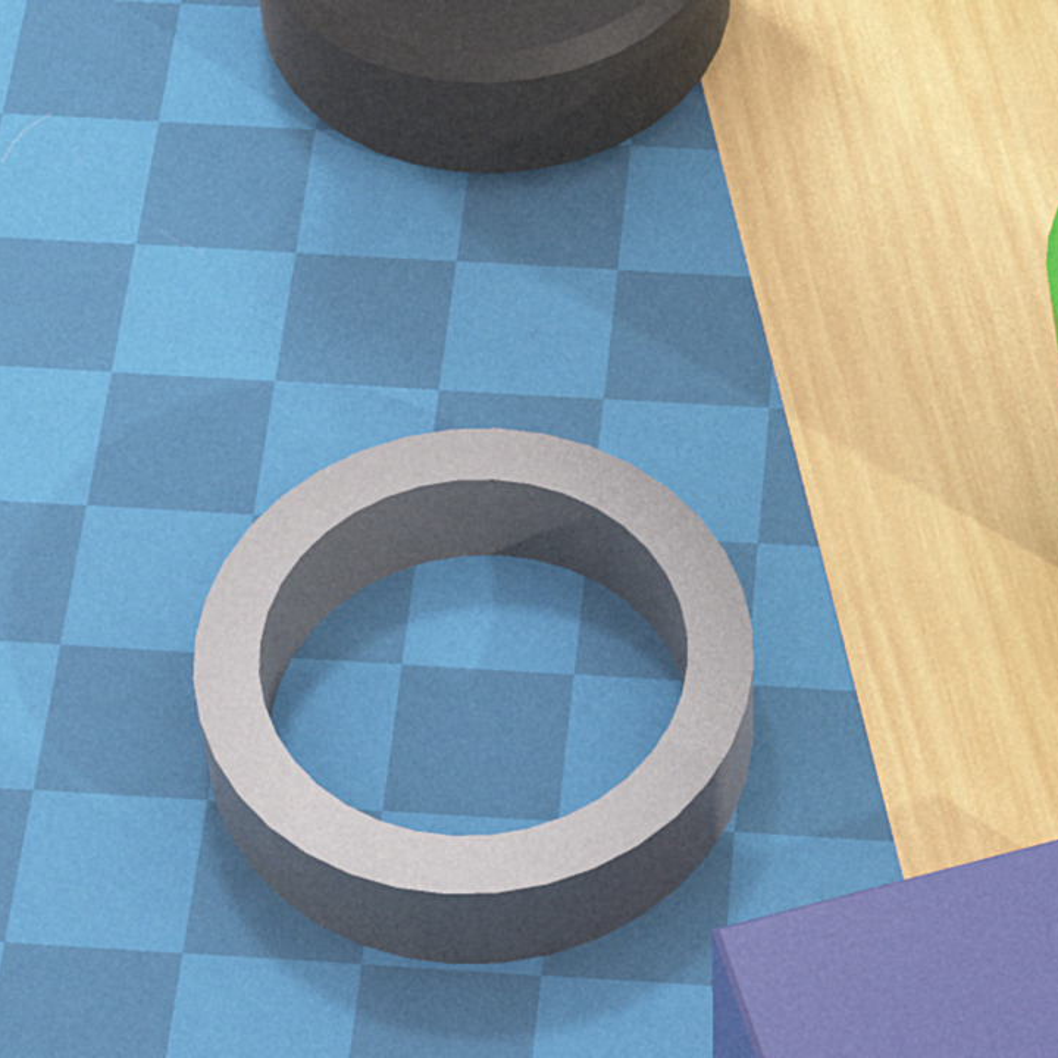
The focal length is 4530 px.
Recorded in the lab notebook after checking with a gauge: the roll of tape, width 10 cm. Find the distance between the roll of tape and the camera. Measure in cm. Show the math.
True size = 10.0 cm (your figure)
Endpoints: (197, 696), (753, 696)
Size in pixels = 753 − 197 = 556 px
Distance from the camera = focal length × true size ÷ size in pixels = 4530 × 10.0 ÷ 556 = 81.5 cm
